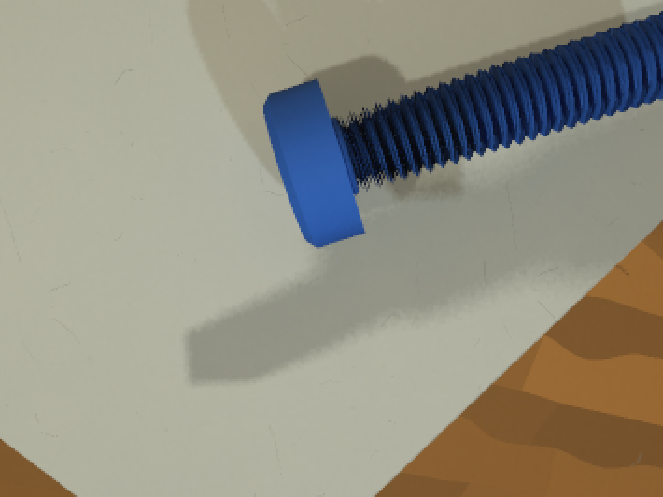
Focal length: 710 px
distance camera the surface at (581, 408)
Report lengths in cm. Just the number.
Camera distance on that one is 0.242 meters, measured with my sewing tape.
24.2

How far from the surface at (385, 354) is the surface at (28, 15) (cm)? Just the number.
12.4

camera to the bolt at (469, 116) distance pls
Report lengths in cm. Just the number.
15.8

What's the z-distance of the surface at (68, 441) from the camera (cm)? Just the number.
19.9

